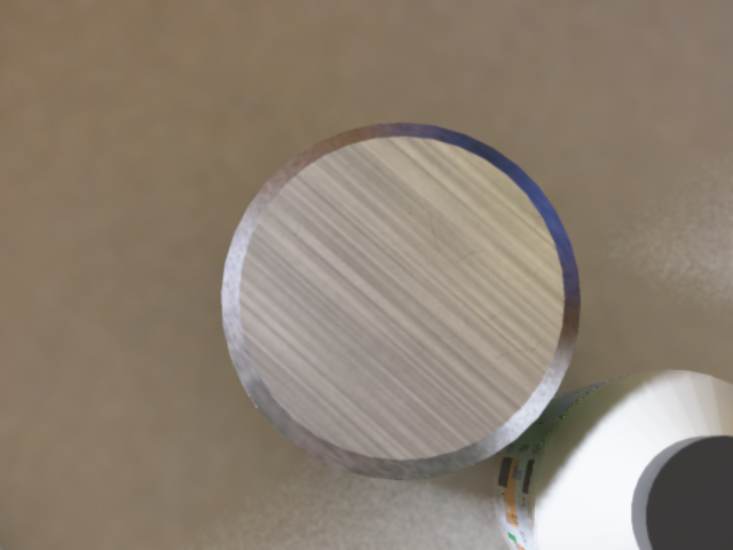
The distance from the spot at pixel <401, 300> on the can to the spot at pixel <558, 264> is 3.3 centimetres.
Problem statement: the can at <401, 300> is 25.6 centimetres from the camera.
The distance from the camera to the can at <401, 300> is 25.6 centimetres.
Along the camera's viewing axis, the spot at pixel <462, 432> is 25.2 centimetres out.
